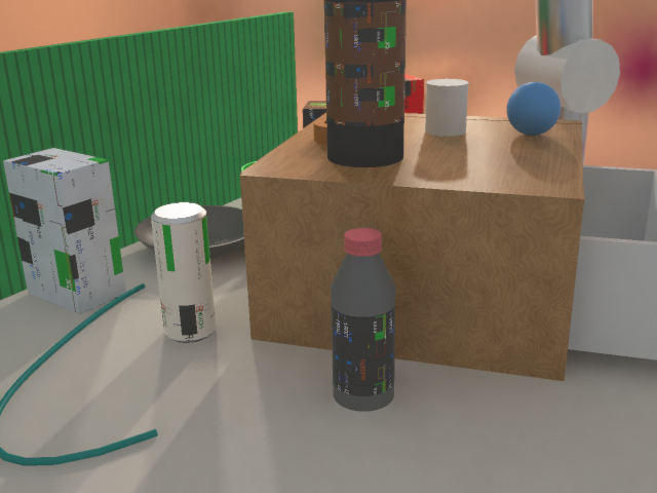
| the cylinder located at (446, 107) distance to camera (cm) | 82 |
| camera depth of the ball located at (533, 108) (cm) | 79 |
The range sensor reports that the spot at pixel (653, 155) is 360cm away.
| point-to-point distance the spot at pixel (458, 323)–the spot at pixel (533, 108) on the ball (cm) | 23 |
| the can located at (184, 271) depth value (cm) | 67 |
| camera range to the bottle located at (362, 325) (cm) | 57 |
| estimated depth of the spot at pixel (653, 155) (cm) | 360 |
